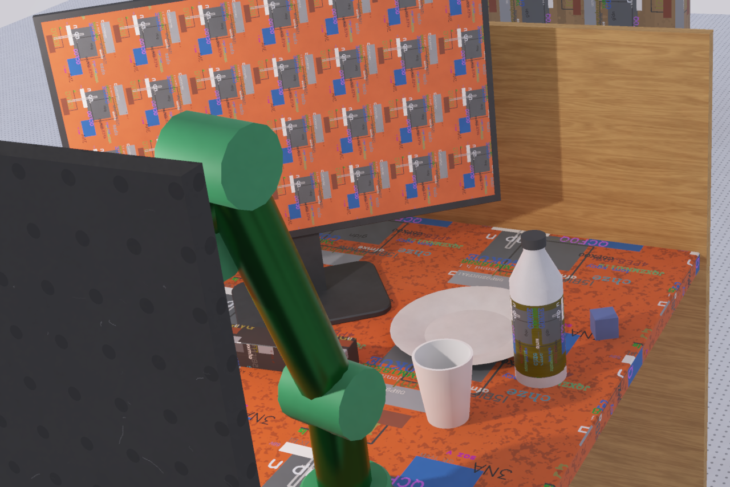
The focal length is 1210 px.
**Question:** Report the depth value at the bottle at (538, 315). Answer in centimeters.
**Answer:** 145.2

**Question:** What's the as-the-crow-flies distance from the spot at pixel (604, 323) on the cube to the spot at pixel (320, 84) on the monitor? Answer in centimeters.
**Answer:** 49.4

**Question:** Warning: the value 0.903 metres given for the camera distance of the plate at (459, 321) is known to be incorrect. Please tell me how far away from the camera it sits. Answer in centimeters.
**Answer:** 166.1

